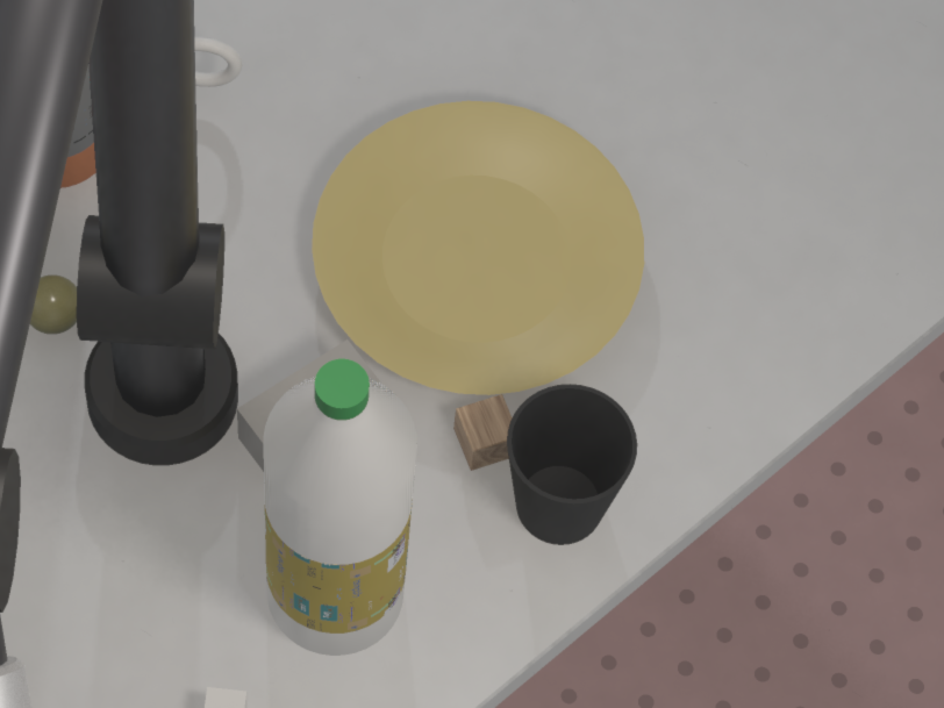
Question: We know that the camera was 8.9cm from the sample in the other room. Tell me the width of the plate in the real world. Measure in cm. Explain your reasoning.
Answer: Depth ≈ 195.9 cm
Edges: (312, 248), (643, 248)
Span in pixels = 643 - 312 = 331 px
Focal length ≈ 2910 px
Physical span = depth · span in pixels / focal length = 195.9 · 331 / 2910 = 22.3 cm
